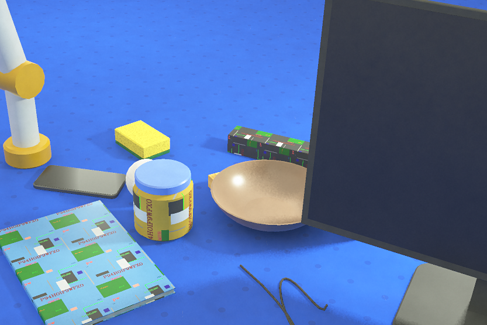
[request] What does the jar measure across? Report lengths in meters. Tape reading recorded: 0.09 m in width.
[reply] From what you told me, 0.09 m.
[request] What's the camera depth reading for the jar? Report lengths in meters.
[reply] That's 1 m.
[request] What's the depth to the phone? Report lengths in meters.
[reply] Depth: 1.17 m.
